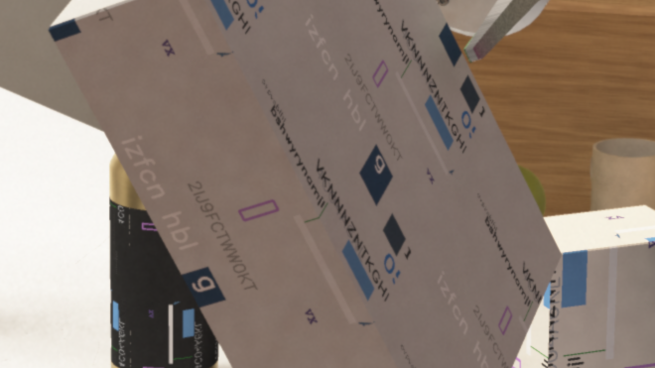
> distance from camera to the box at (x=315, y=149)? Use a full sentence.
The depth of the box at (x=315, y=149) is 1053 mm.
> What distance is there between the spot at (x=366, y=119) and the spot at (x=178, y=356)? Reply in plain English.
Straight-line distance, the spot at (x=366, y=119) to the spot at (x=178, y=356): 787 mm.
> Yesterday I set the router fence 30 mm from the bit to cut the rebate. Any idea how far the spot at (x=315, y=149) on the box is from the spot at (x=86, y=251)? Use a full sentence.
The spot at (x=315, y=149) on the box and the spot at (x=86, y=251) are 1116 mm apart.
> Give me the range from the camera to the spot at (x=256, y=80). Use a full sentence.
The depth at the spot at (x=256, y=80) is 1029 mm.
